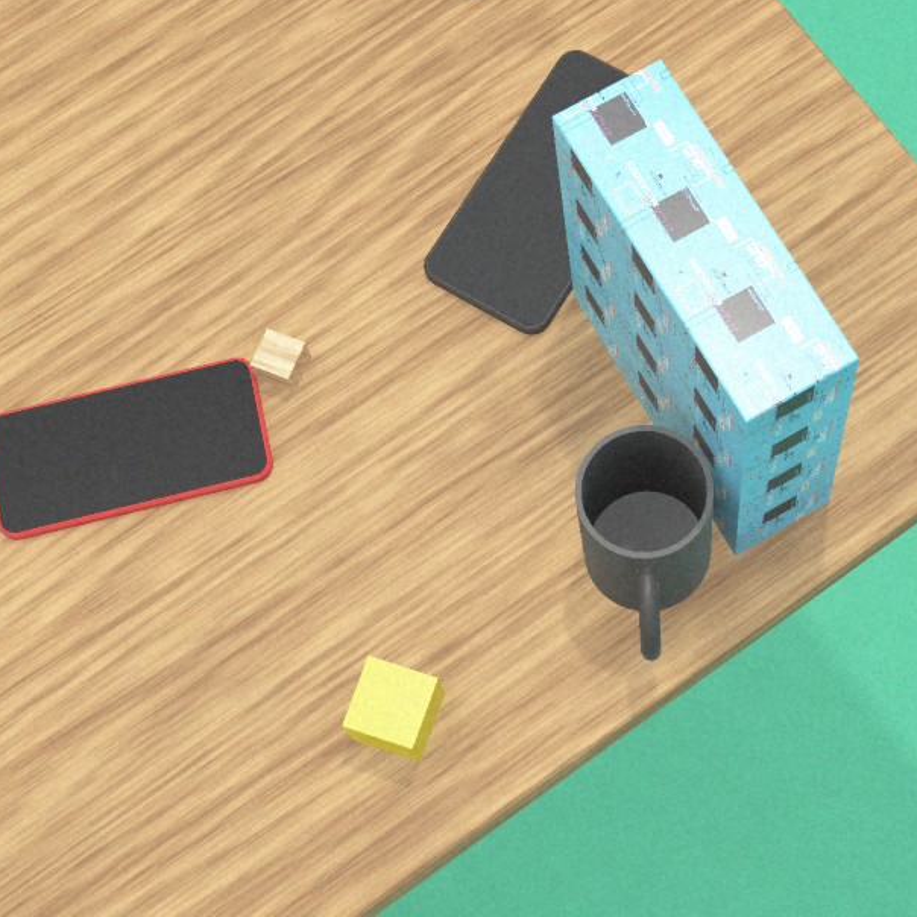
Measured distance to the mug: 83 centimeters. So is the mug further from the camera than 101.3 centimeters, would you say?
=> nope
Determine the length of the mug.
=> 7.9 centimeters
